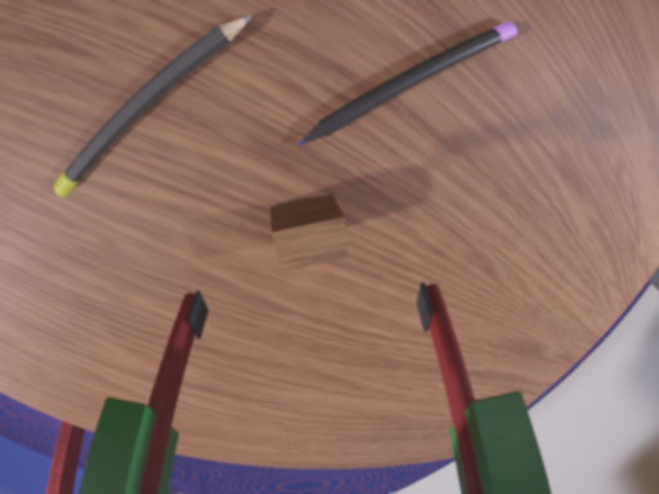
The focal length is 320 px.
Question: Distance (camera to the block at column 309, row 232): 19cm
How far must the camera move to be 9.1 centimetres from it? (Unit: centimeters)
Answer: That comes to 9.9 centimetres.

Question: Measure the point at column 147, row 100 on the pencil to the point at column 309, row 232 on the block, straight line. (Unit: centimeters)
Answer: I get 12.5 centimetres.

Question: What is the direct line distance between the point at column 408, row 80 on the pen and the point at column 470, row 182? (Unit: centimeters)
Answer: 10.2 centimetres

